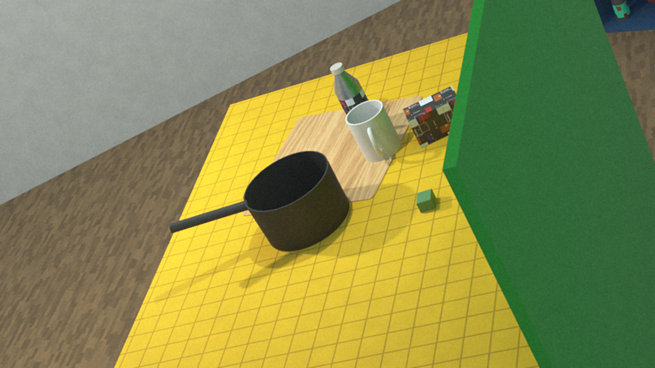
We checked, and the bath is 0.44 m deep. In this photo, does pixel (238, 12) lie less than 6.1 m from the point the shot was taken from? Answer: yes
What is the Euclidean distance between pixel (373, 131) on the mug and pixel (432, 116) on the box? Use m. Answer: 0.13 m
